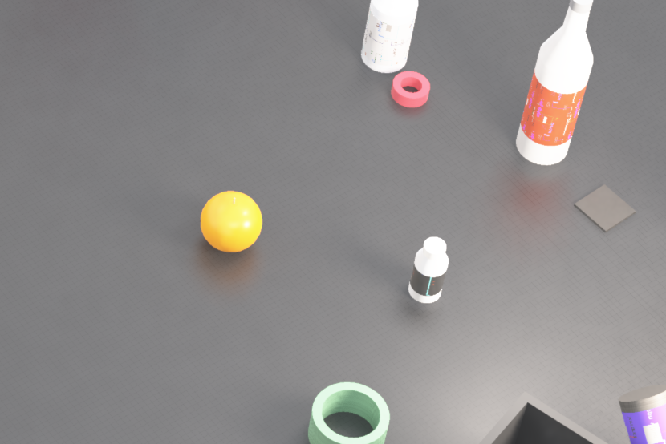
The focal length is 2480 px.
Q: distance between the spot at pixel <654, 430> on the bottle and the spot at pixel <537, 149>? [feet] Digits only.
1.9
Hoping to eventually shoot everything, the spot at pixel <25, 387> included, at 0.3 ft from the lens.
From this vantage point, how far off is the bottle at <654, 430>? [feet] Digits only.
10.2
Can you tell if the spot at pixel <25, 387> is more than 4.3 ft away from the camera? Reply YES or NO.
YES.
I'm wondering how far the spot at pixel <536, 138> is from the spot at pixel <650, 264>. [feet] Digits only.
0.8
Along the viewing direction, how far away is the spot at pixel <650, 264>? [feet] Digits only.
11.4
